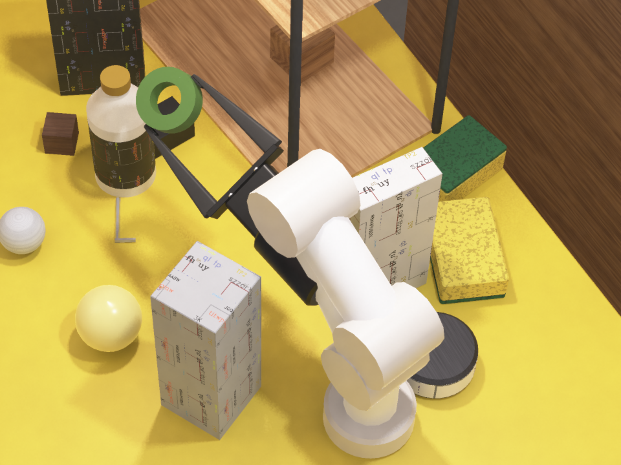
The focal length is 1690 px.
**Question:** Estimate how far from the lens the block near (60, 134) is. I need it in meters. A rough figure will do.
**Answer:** 1.8 metres.

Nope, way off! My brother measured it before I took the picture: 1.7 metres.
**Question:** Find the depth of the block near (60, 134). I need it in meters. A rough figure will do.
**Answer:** 1.7 metres.

